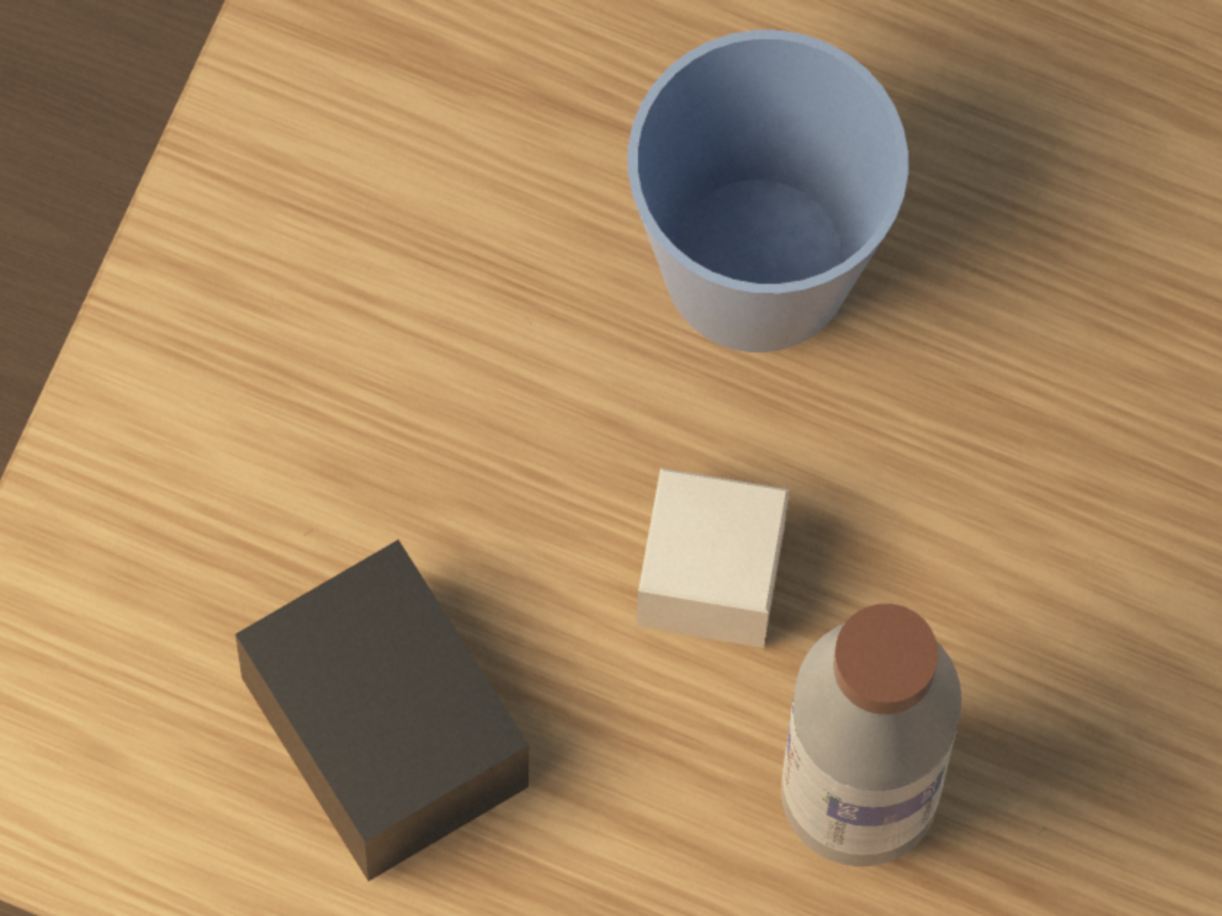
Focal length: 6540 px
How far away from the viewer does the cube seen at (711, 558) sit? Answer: Somewhere near 6.6 ft.
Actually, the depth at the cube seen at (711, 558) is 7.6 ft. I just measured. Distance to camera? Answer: That's 7.6 ft.
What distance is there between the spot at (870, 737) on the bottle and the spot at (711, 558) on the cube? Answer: I get 0.5 ft.
